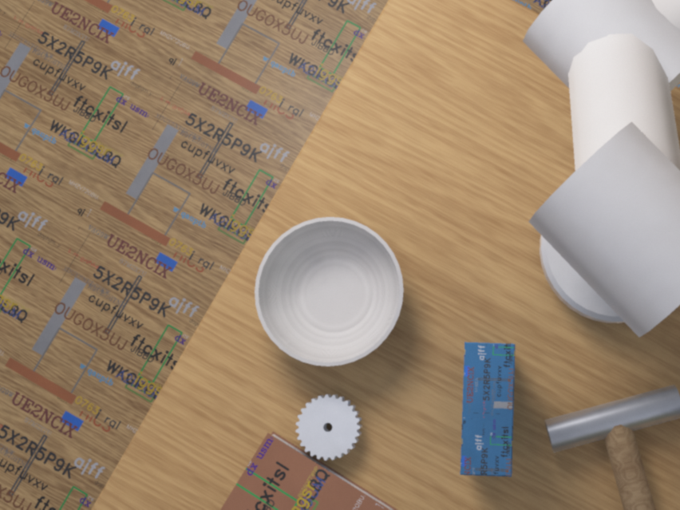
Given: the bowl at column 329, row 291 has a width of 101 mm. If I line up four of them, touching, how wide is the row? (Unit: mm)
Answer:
404 mm
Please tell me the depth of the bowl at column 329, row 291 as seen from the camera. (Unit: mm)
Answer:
about 859 mm
